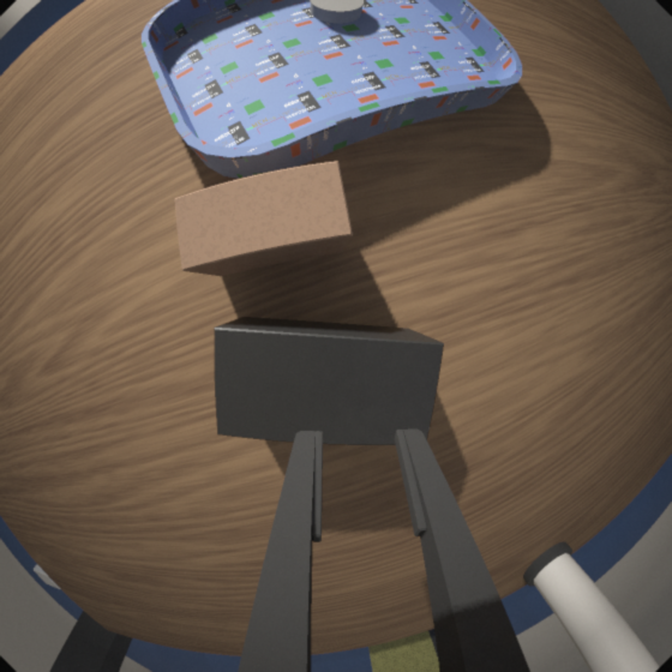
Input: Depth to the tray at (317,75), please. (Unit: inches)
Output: 6.2
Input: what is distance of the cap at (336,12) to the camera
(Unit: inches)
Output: 5.2
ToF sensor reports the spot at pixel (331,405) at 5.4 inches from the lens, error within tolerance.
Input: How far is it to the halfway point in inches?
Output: 2.7
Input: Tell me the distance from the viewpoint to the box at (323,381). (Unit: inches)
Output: 5.3
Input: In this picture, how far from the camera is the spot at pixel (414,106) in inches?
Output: 5.7
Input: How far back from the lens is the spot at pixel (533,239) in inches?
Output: 7.6
